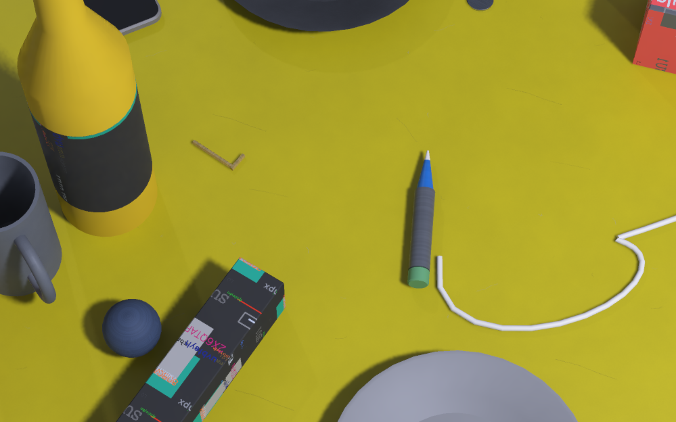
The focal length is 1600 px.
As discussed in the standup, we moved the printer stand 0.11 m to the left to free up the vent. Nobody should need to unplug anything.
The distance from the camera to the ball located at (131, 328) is 1.138 m.
